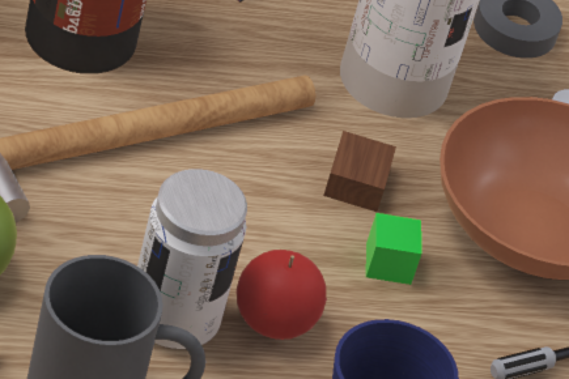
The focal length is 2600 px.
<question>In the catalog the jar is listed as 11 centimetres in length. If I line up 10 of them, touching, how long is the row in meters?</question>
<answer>1.1 m.</answer>
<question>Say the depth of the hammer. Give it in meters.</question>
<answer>Around 1.91 m.</answer>
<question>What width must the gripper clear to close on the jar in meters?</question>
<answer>Around 0.06 m.</answer>
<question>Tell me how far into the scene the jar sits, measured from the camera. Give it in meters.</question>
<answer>Around 1.73 m.</answer>
